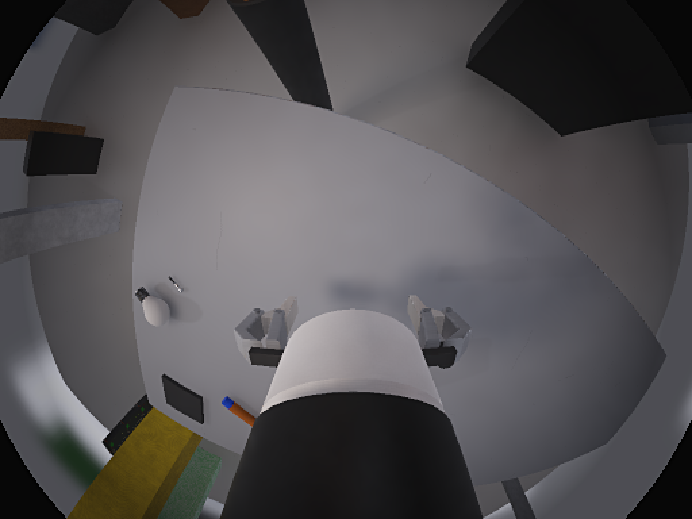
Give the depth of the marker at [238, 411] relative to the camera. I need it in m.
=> 0.258
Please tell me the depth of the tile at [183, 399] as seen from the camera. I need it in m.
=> 0.272
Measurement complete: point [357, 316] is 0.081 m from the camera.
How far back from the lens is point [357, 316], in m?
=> 0.081
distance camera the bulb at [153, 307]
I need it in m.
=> 0.191
